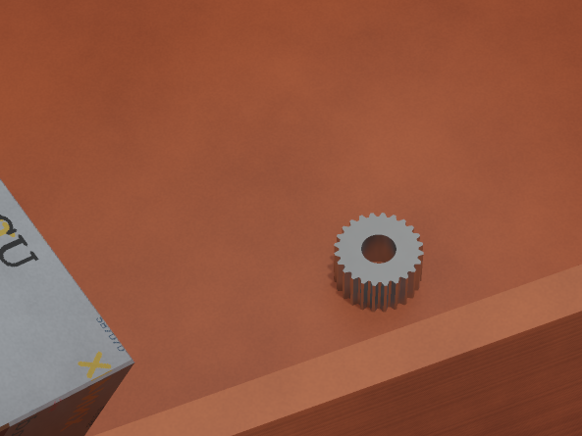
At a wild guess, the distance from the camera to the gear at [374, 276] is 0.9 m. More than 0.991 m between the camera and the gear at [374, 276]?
No
